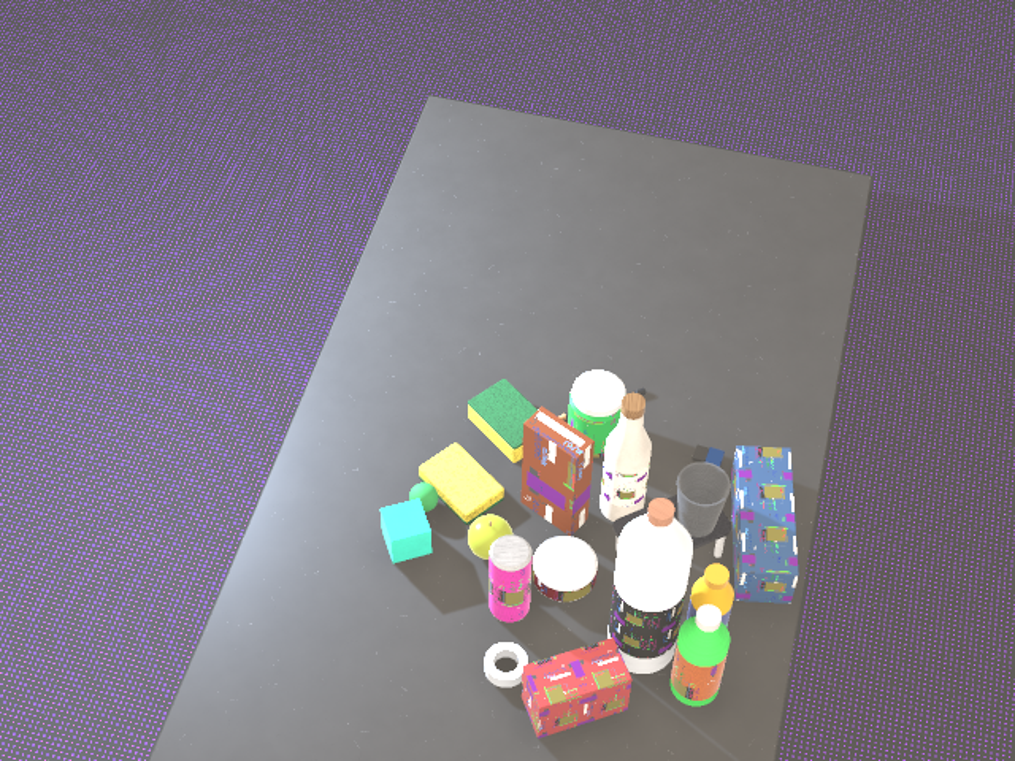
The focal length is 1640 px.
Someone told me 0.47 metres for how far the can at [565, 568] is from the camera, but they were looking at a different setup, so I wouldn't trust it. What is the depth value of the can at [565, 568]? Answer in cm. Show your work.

True span ≈ 8.3 cm
Opposite edges: (533, 569), (597, 569)
Apparent span = 597 − 533 = 64 px
Distance from the camera = focal length × true span ÷ apparent span = 1640 × 8.3 ÷ 64 = 212.7 cm
